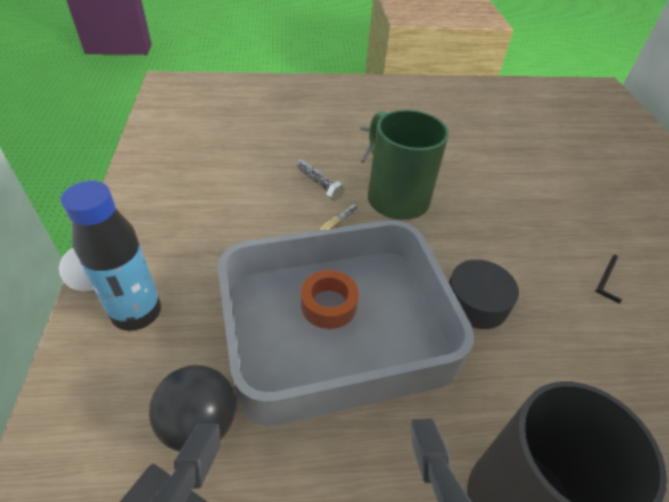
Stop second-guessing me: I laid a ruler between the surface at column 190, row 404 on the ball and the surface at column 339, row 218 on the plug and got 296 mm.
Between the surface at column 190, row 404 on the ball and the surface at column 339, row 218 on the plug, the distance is 296 mm.
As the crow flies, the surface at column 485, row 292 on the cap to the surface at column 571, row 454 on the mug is 167 mm.
